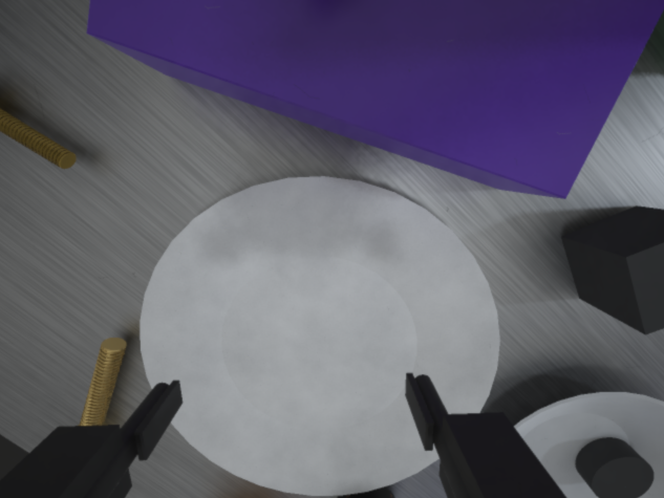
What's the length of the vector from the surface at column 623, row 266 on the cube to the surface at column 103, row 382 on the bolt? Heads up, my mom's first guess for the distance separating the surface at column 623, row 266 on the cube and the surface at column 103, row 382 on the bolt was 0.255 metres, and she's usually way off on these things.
My estimate is 0.341 metres.
